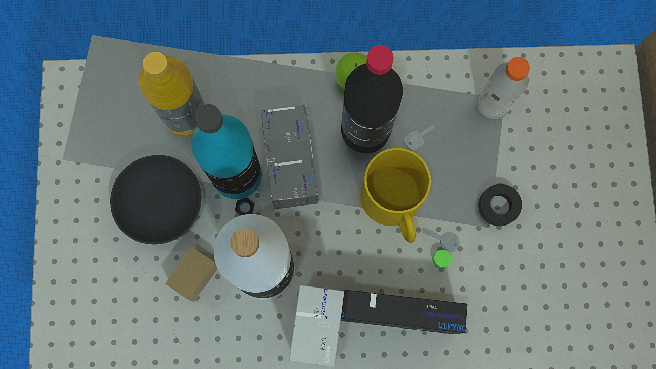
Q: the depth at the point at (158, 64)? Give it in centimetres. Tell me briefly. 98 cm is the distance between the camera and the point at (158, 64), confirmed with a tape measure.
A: The stated value is 98 cm.
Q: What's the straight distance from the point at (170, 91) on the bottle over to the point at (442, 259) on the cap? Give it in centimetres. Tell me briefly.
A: It comes to 45.3 cm.
